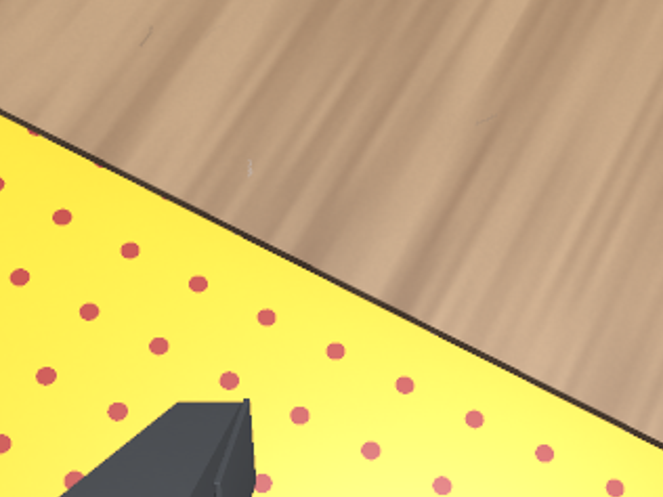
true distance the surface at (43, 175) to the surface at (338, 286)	5 cm
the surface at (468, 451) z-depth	19 cm
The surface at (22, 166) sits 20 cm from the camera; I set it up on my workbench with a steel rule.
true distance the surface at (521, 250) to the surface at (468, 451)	3 cm
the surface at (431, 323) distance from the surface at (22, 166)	7 cm
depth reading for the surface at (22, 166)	20 cm
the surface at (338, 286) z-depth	19 cm
